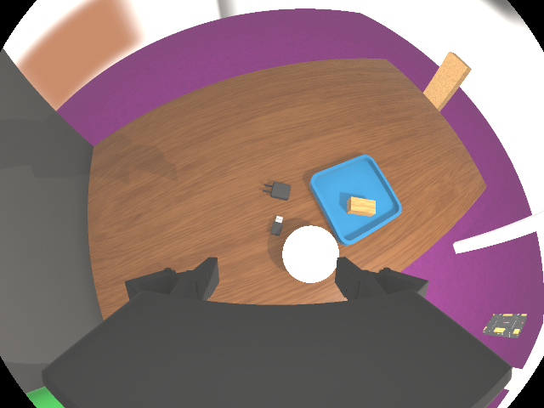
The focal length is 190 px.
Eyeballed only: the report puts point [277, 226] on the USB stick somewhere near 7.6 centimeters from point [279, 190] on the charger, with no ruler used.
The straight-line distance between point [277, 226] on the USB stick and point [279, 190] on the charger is 6.9 centimeters.
